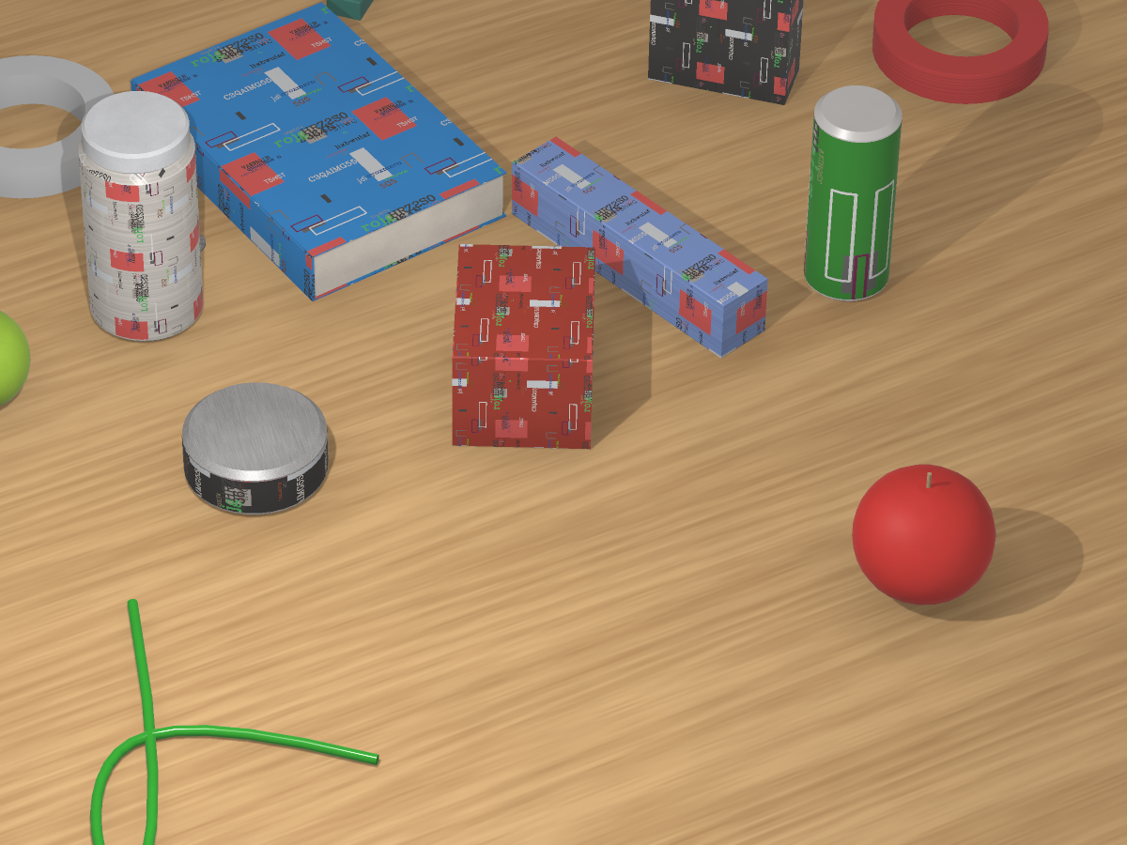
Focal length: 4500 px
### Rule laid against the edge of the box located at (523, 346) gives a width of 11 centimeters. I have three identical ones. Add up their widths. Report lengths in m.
0.33 meters

